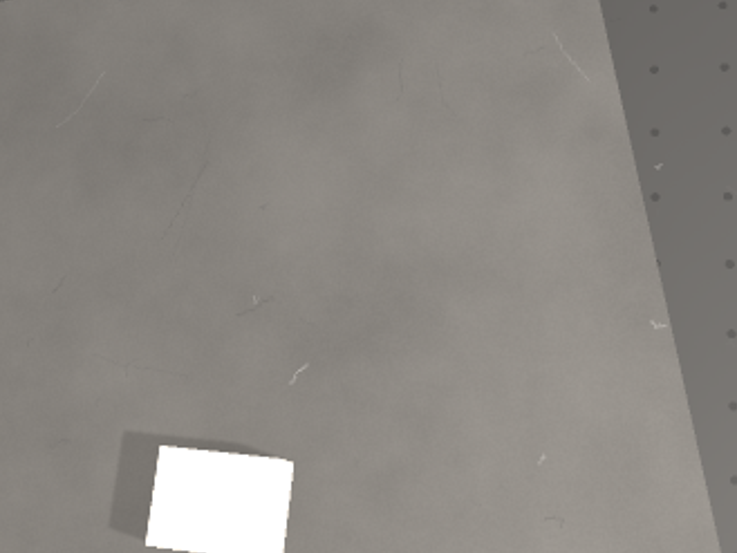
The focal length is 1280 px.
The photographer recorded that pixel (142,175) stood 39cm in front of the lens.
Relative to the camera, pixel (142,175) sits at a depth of 39cm.
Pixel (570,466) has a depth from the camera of 34cm.
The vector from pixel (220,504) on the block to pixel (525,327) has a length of 10cm.
